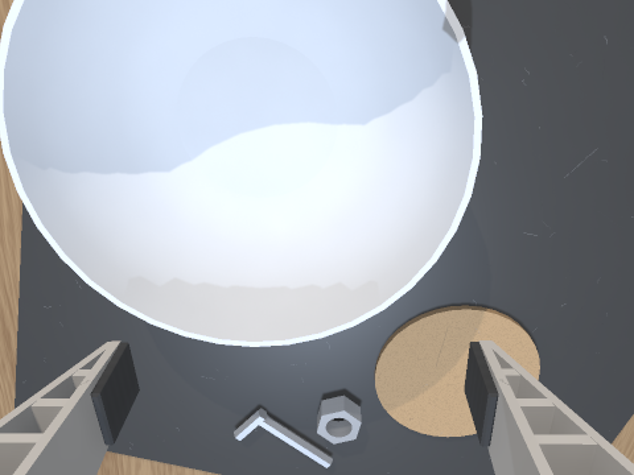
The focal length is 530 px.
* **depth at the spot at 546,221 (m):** 0.28
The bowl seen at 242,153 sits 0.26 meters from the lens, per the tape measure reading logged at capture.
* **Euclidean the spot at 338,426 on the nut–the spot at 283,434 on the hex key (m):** 0.04
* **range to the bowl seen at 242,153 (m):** 0.26
